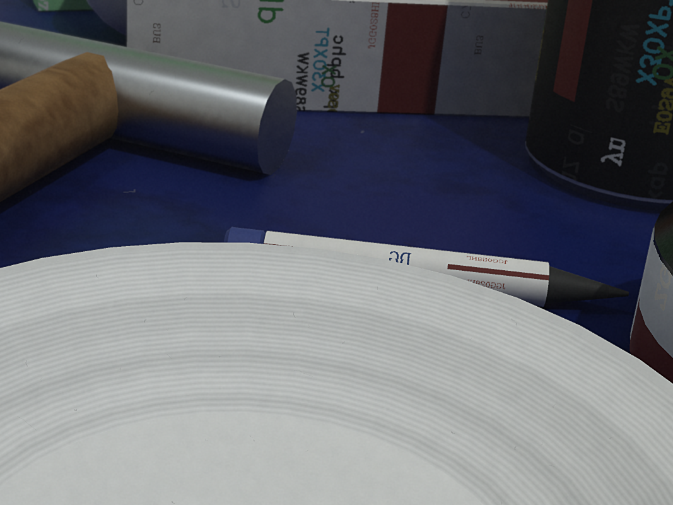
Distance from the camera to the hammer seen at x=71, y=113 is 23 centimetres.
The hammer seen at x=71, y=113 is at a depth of 23 centimetres.
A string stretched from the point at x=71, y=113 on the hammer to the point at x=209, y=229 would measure 4 centimetres.
